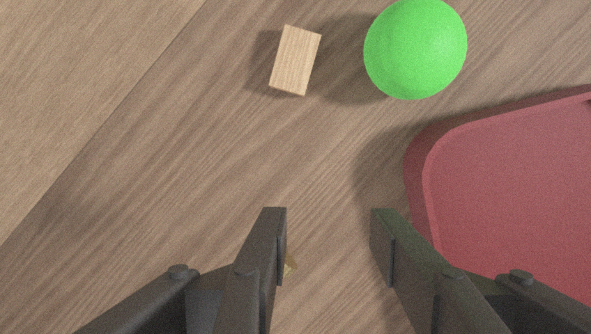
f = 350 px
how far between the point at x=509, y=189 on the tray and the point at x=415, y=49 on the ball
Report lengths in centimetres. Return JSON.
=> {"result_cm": 16.8}
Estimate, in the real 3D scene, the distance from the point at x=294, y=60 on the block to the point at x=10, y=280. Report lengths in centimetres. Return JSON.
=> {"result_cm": 32.2}
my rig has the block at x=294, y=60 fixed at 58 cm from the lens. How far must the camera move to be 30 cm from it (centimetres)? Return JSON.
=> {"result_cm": 28}
